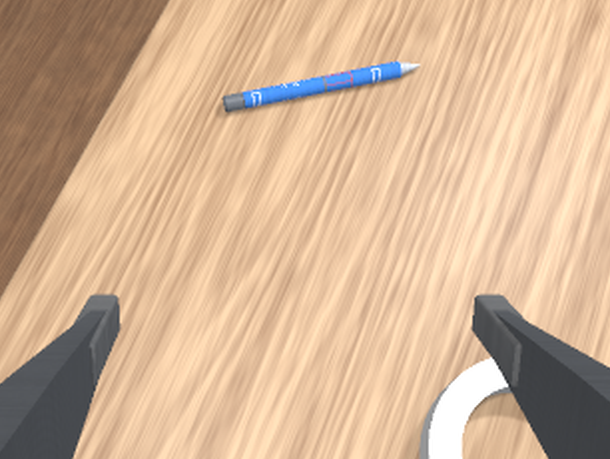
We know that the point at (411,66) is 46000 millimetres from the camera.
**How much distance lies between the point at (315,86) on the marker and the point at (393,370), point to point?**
193 millimetres

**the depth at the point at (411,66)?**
46000 millimetres can't be right. It looks like about 531 millimetres.

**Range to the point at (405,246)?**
489 millimetres

